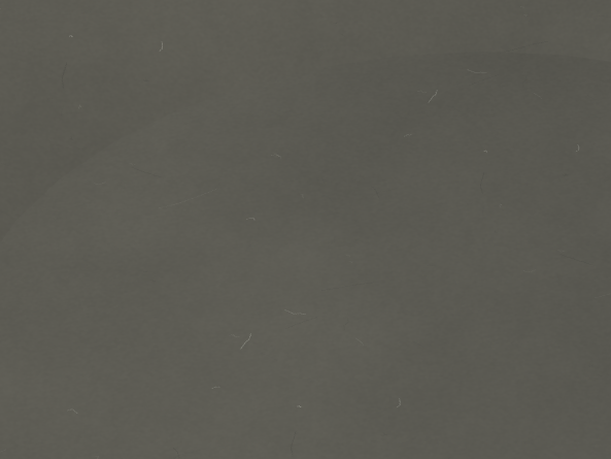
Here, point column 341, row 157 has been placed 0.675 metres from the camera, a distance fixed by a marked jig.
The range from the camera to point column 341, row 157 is 0.675 metres.
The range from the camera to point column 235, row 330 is 0.638 metres.
